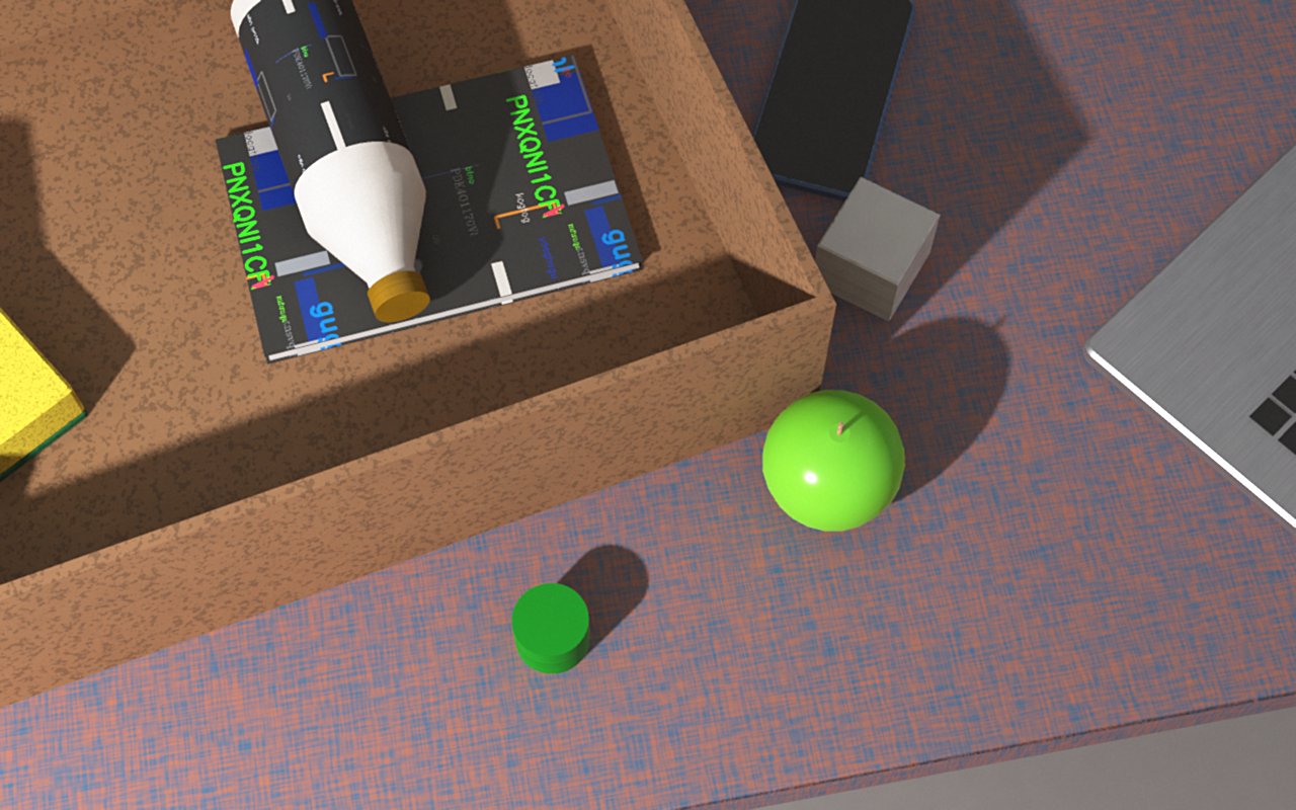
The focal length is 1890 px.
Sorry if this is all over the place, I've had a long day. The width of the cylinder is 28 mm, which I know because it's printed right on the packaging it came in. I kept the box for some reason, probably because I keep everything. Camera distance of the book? Approximately 790 mm
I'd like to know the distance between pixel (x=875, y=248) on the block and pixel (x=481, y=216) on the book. Approximately 165 mm
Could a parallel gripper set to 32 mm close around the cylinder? Yes
